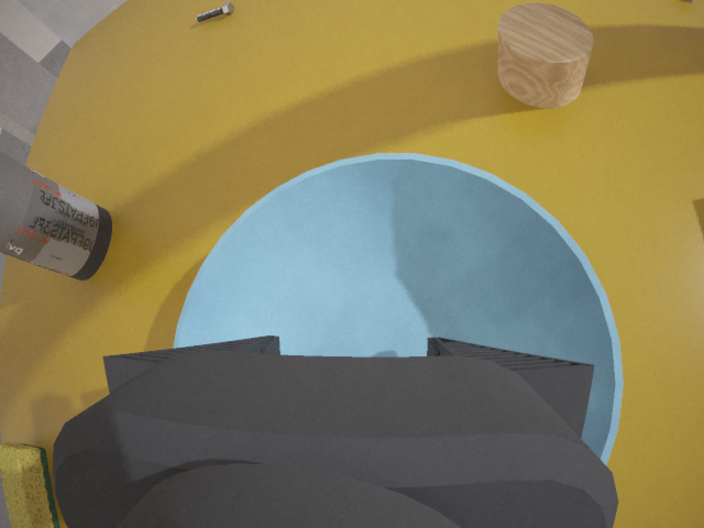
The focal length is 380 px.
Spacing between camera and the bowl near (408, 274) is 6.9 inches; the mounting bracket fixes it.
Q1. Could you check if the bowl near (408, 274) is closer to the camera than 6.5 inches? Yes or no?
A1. No

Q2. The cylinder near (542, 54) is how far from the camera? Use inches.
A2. 6 inches

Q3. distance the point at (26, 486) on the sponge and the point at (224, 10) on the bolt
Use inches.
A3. 18.5 inches

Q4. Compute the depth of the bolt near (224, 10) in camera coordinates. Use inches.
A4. 11.8 inches

